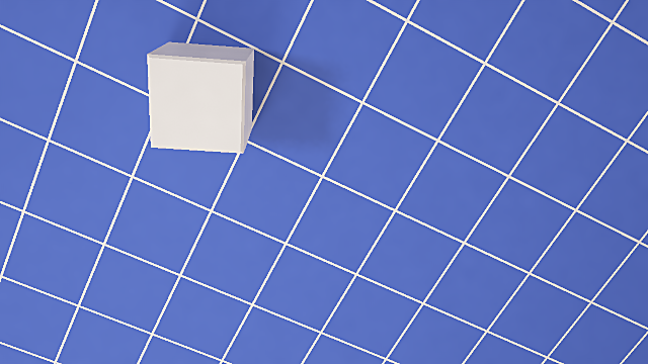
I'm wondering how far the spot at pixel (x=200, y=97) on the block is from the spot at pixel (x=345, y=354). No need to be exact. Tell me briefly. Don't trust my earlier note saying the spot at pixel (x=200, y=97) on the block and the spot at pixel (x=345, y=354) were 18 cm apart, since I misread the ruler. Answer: roughly 22 cm
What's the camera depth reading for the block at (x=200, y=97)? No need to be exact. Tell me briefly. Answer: Roughly 28 cm.
